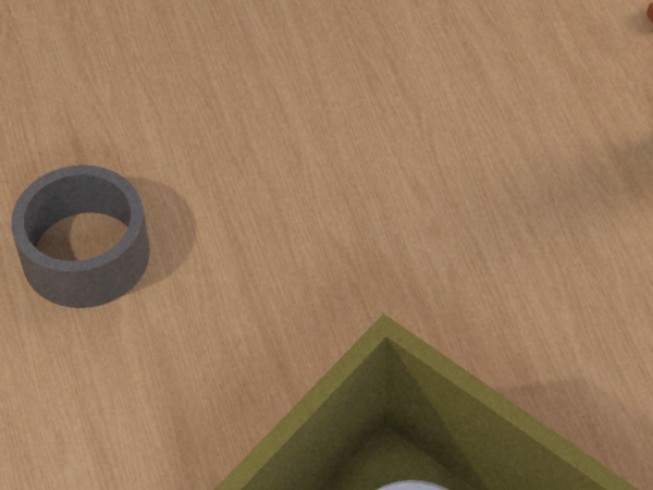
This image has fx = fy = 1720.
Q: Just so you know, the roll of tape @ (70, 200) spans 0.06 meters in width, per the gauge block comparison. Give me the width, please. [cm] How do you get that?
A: Actual size = 6.0 cm (from the question)
There's nothing to calculate: the width is 6.0 cm.
